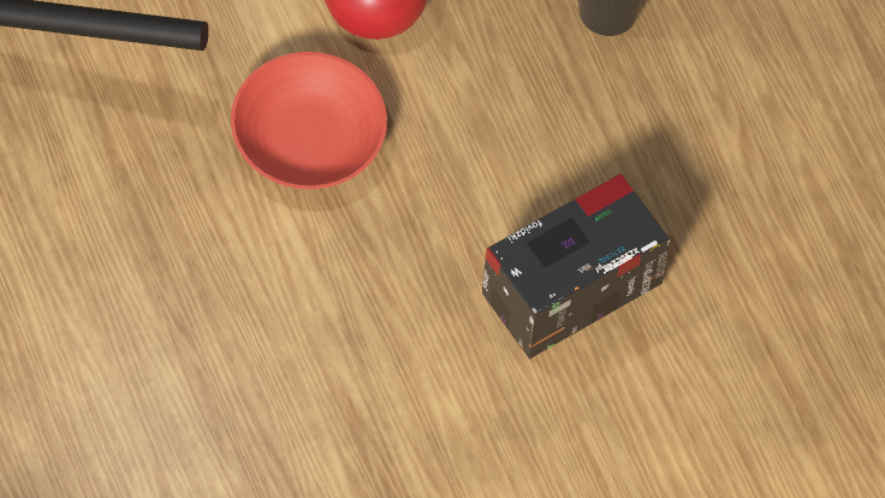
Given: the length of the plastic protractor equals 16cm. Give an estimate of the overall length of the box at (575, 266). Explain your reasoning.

Depth: about 399.6 cm
Edge pixels: (495, 311), (655, 220)
Size in pixels = sqrt((655 - 495)^2 + (311 - 220)^2) = 184 px
Focal length: about 5430 px
Real size = depth * size in pixels / focal length = 399.6 * 184 / 5430 = 13.5 cm
